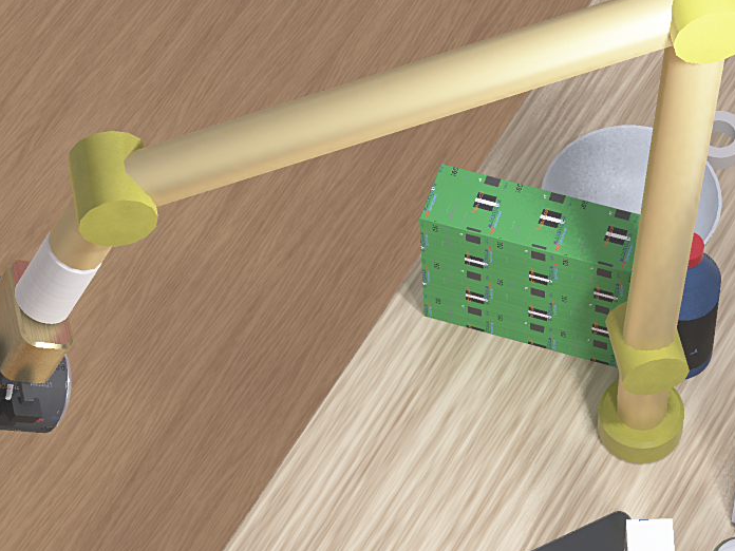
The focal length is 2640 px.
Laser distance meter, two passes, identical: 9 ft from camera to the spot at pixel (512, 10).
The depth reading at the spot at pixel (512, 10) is 9 ft.
